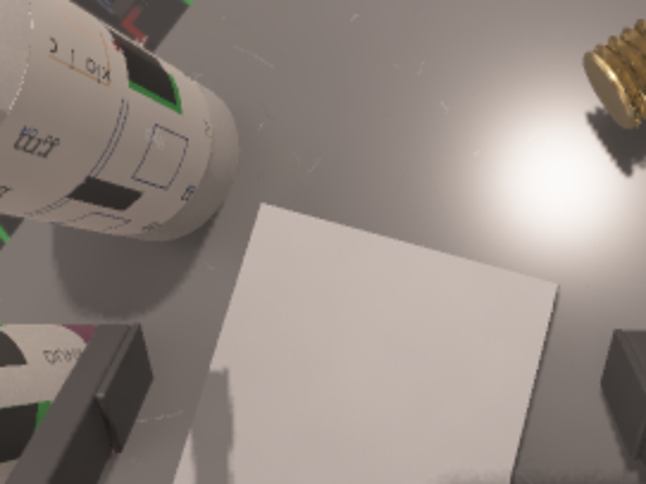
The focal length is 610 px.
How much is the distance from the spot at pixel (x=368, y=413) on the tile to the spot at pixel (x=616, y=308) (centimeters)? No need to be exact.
Approx. 6 centimetres.
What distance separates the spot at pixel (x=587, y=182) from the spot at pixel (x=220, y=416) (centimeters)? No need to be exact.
Approx. 11 centimetres.
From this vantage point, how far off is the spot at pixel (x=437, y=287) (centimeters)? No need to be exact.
Approx. 15 centimetres.
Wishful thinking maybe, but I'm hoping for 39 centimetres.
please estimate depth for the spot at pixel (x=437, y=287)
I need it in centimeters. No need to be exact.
Approx. 15 centimetres.
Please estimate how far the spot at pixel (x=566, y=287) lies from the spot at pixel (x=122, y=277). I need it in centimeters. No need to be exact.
Approx. 13 centimetres.
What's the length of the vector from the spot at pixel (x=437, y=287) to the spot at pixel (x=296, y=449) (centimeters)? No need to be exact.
Approx. 5 centimetres.
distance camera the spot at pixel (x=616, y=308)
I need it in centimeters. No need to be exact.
Approx. 14 centimetres.
